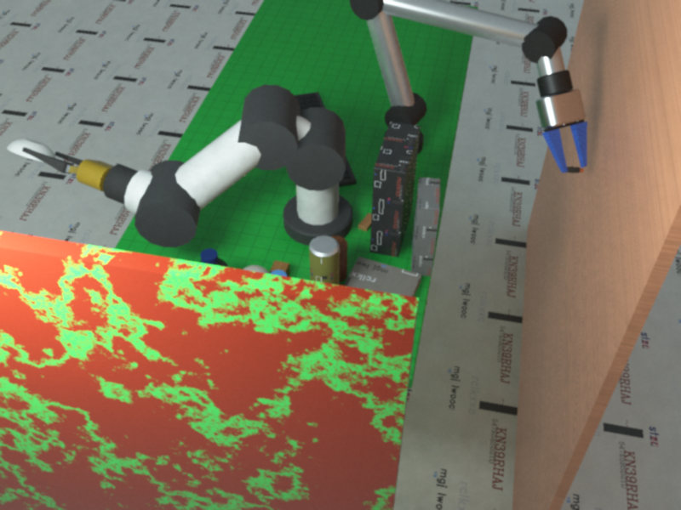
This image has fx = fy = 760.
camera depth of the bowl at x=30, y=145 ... 141 cm
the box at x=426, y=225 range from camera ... 138 cm
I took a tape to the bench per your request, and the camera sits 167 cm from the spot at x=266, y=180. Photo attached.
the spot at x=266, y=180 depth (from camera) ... 167 cm
